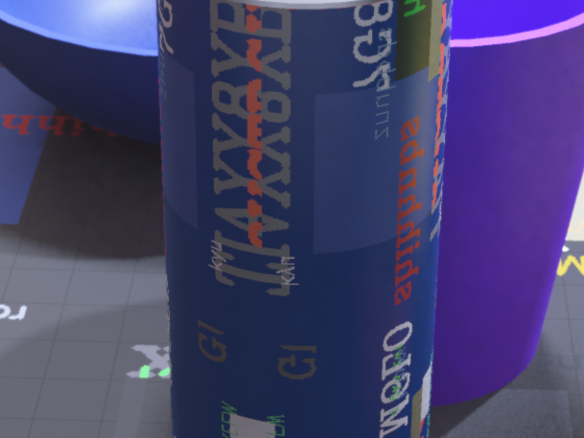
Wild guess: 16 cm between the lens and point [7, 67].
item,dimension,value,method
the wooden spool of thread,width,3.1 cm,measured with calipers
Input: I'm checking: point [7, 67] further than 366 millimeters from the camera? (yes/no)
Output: yes
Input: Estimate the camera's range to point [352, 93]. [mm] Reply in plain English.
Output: Point [352, 93] has a depth from the camera of 320 millimeters.
